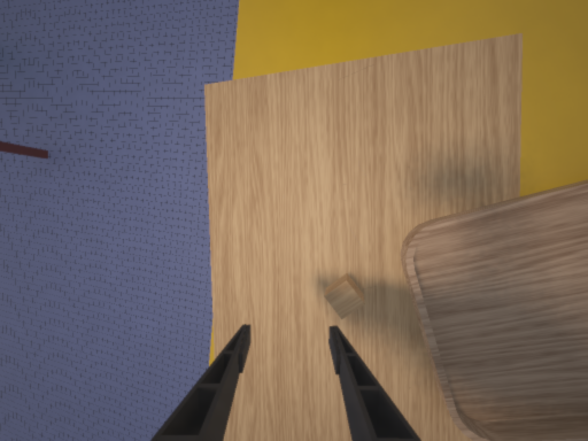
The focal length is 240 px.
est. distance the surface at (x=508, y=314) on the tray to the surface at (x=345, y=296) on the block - 15 cm
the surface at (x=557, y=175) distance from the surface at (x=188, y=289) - 120 cm
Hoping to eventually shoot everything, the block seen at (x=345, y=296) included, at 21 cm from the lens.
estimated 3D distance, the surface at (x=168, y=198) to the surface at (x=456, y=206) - 115 cm
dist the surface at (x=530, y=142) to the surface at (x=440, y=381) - 23 cm
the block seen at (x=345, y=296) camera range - 23 cm
